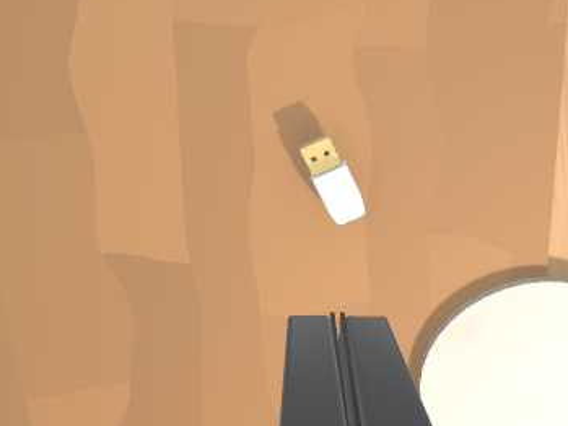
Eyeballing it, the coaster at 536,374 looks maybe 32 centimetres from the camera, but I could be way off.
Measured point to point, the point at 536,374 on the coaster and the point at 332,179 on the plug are 13 centimetres apart.
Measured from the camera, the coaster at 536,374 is 36.4 centimetres away.
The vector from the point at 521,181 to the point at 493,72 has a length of 4.7 centimetres.
